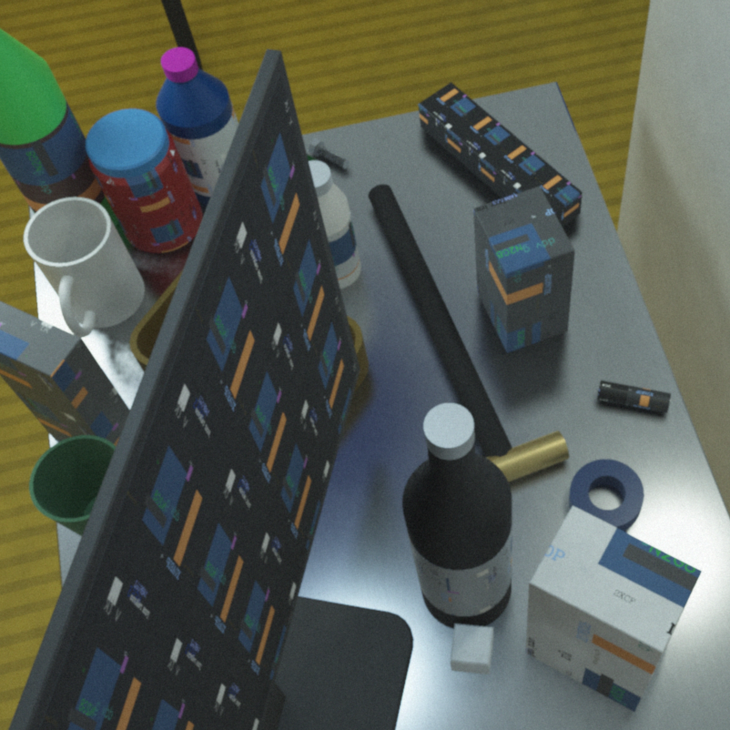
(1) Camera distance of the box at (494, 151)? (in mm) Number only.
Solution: 1083
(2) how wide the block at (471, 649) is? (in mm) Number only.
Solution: 32
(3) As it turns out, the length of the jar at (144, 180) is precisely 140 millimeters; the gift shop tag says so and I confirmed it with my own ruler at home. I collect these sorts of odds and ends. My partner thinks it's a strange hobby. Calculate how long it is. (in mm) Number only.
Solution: 140
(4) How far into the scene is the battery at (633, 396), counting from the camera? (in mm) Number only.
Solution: 980
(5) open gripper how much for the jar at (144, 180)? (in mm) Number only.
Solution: 76
